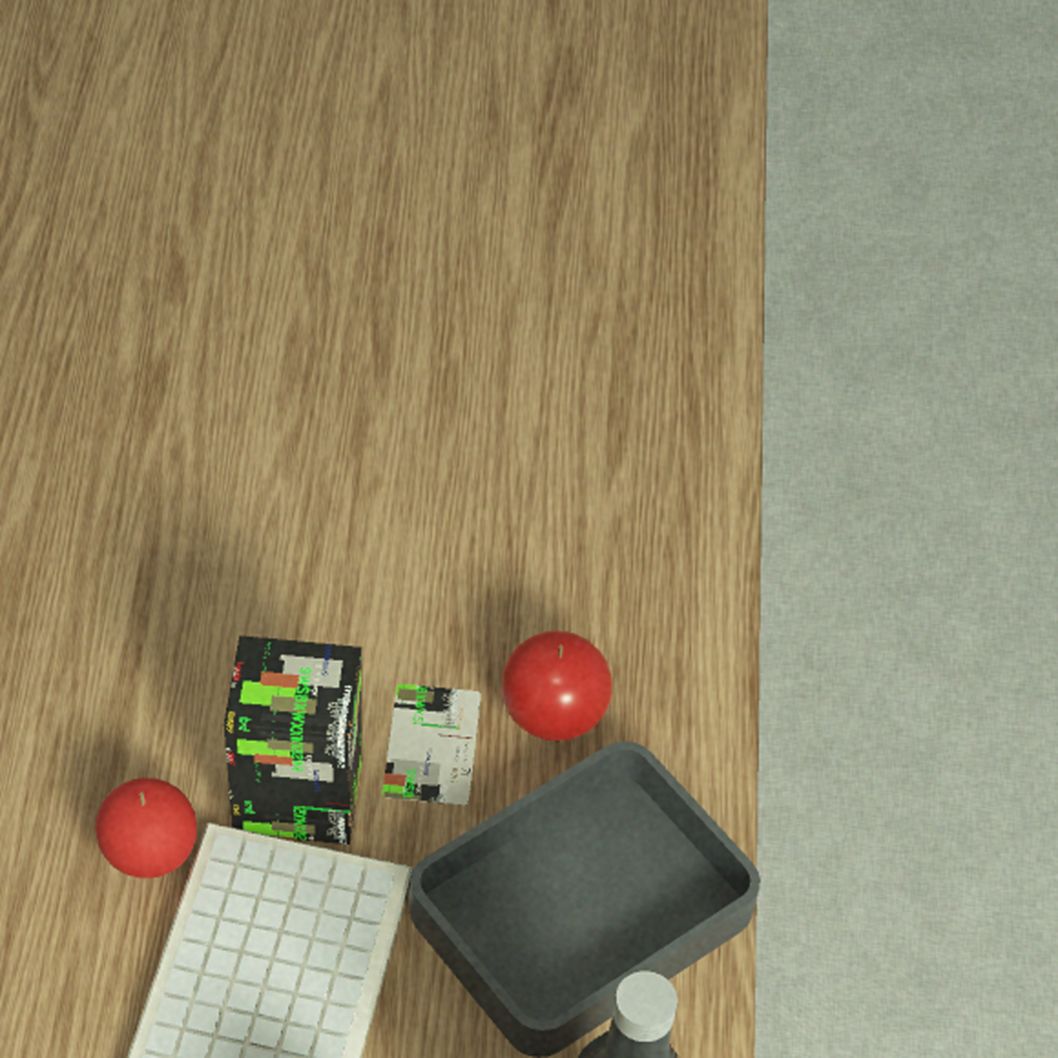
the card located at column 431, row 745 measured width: 0.05 metres.
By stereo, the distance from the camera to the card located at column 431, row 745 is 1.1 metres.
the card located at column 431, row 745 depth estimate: 1.1 metres.
